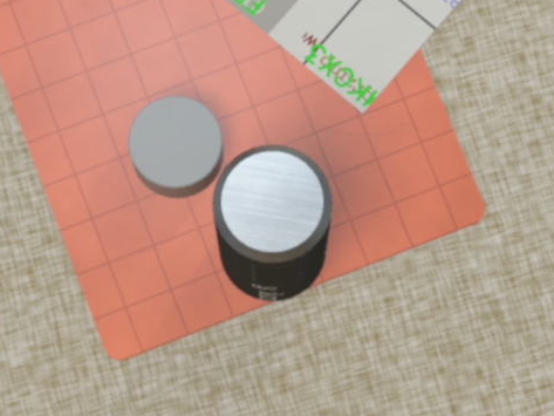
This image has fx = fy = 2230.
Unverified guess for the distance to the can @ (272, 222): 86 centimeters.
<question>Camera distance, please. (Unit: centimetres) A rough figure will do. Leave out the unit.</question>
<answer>98</answer>
